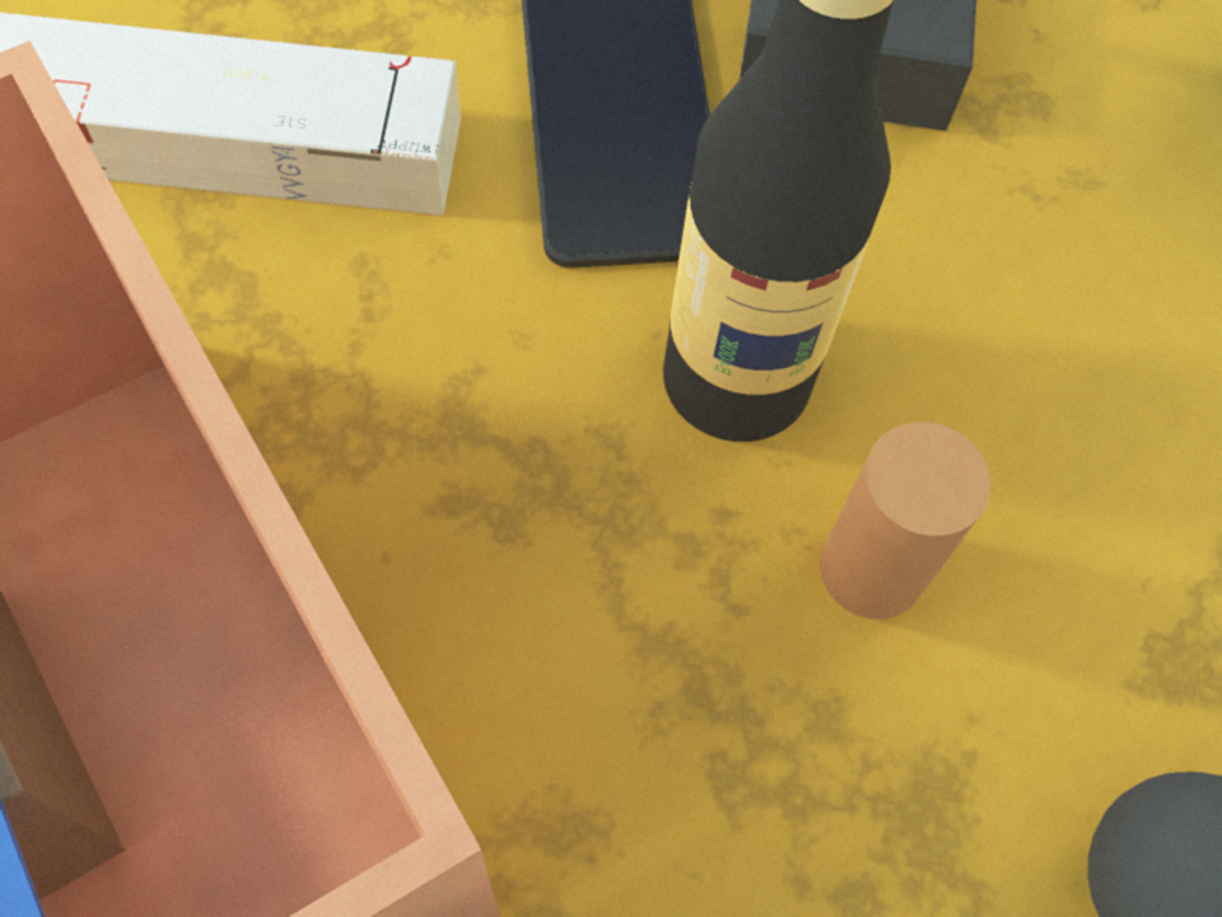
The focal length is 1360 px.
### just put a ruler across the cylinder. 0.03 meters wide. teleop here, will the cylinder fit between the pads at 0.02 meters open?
no

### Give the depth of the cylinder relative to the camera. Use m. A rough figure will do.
Depth: 0.34 meters.

